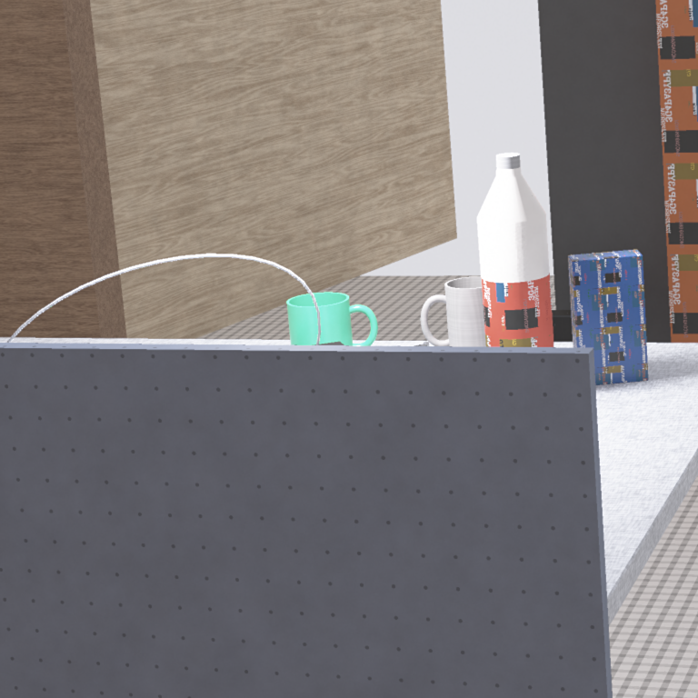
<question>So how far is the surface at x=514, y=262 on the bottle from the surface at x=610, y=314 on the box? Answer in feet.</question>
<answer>~0.5 feet</answer>
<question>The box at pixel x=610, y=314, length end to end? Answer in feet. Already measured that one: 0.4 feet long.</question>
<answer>0.4 feet</answer>
